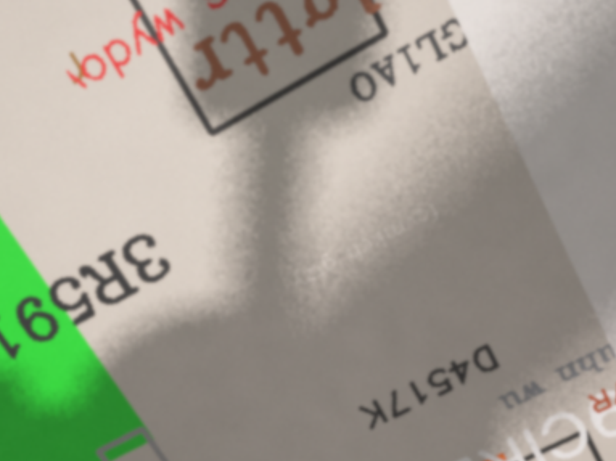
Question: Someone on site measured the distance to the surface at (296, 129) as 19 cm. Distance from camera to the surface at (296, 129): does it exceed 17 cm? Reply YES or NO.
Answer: YES.

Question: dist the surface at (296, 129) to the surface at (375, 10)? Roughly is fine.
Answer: 4 cm

